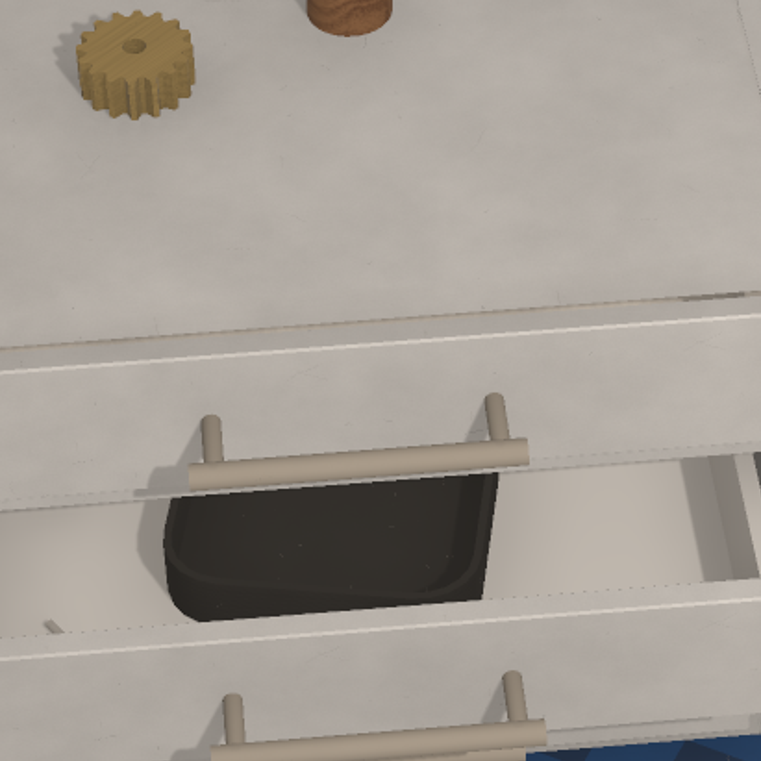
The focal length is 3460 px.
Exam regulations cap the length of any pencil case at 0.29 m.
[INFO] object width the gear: 0.05 m
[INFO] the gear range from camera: 1.41 m
